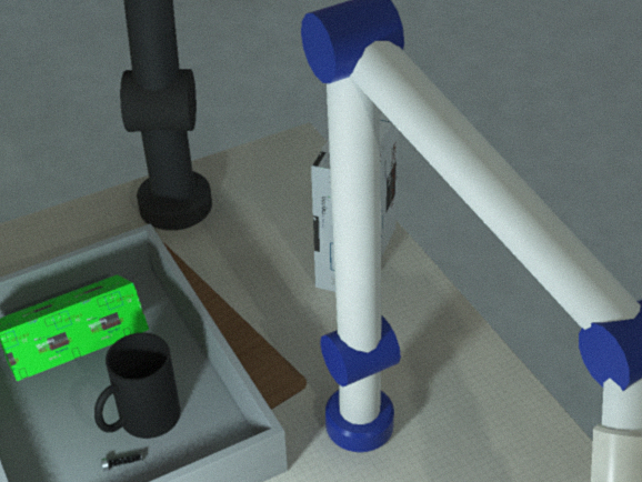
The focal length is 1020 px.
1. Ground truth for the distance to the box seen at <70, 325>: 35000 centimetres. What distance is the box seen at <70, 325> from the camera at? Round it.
About 122 centimetres, going by the photo. Is 35000 centimetres a typo?
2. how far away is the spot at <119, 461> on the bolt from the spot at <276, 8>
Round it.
234 centimetres
